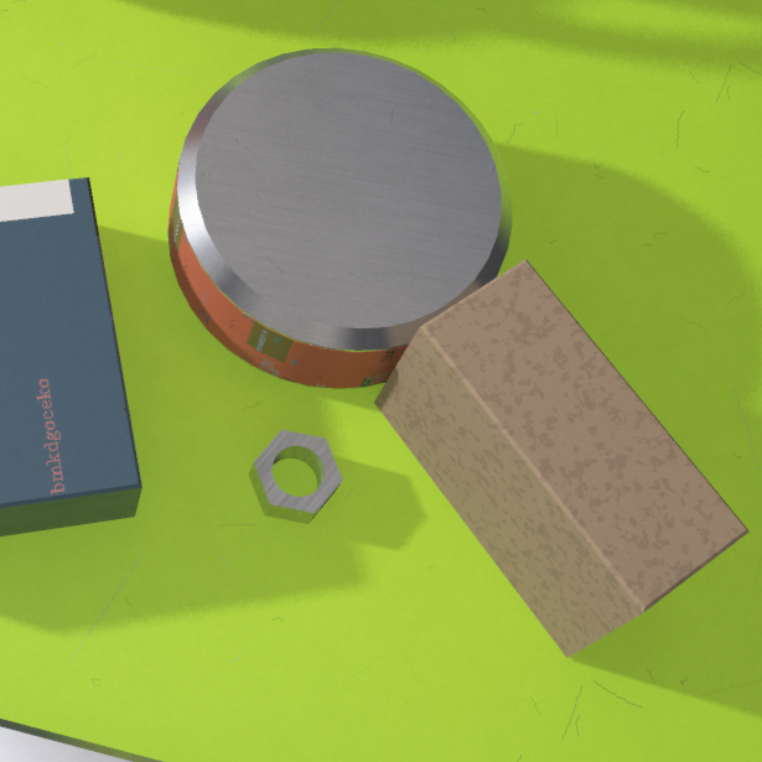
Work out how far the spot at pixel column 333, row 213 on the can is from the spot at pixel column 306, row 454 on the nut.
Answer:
6 centimeters
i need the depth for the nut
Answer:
38 centimeters
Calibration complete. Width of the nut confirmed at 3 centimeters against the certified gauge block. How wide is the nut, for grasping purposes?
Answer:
3 centimeters
